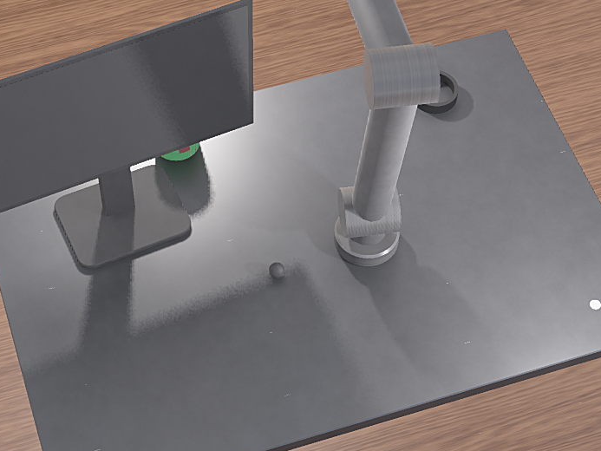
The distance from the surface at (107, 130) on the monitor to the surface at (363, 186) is 0.44m.
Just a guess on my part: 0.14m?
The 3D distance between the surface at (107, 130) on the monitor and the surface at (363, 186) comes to 0.44m.
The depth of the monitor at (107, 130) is 2.56m.
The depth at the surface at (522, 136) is 2.91m.
